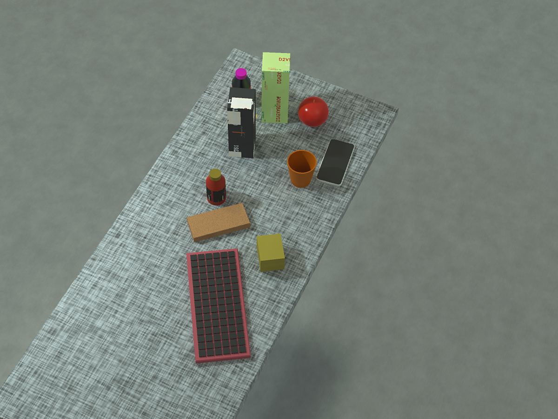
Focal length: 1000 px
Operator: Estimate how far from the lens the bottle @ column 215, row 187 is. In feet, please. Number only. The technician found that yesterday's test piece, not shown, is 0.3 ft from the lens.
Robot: 8.4
